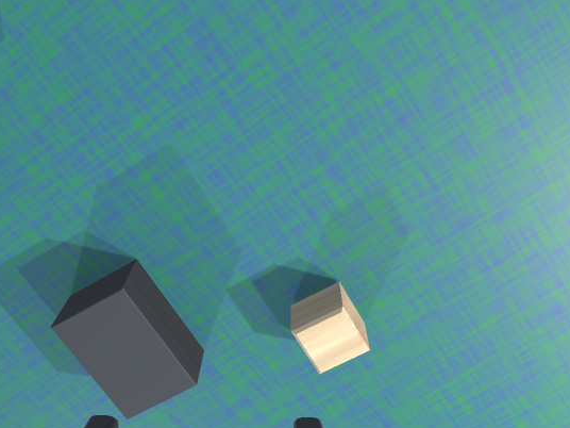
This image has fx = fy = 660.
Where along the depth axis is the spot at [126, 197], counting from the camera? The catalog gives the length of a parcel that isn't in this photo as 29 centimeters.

Roughly 22.4 centimeters from the viewpoint.

